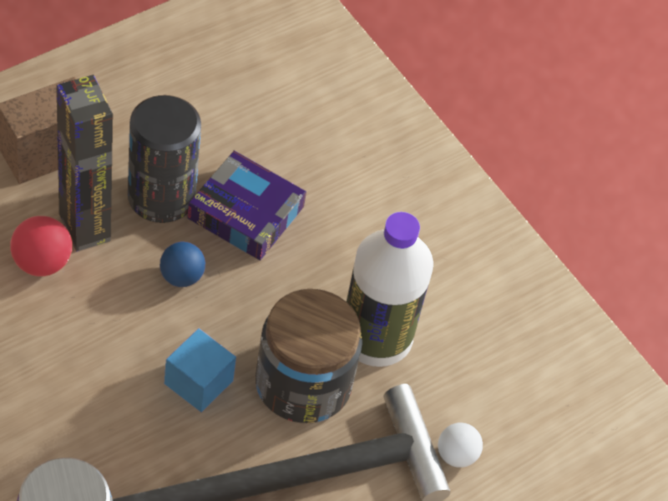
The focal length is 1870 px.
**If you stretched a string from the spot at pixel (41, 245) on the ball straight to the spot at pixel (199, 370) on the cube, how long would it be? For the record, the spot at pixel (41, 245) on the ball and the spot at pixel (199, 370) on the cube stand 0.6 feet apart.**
0.6 feet

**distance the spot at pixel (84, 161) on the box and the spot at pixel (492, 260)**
1.3 feet

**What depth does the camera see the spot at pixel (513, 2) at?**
9.3 feet

